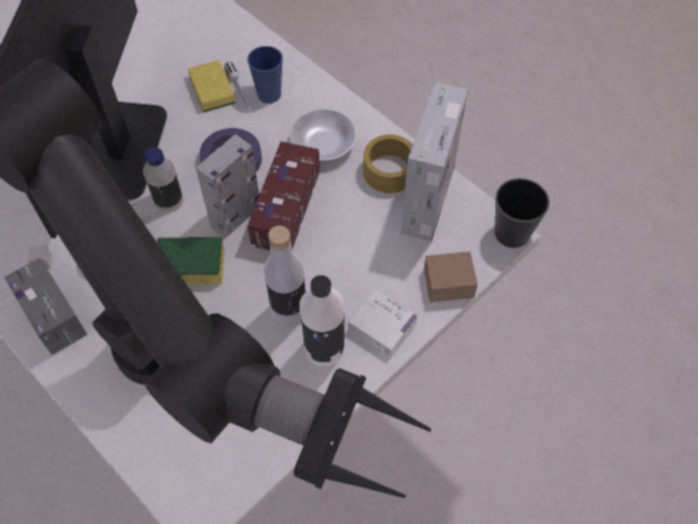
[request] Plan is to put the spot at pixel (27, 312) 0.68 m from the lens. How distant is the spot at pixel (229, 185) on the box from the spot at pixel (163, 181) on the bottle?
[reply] They're about 0.13 m apart.
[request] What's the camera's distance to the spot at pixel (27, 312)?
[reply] Close to 1.3 m.
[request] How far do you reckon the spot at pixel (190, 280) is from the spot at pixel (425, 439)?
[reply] Just about 0.91 m.
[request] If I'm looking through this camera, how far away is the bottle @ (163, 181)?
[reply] Roughly 1.4 m.
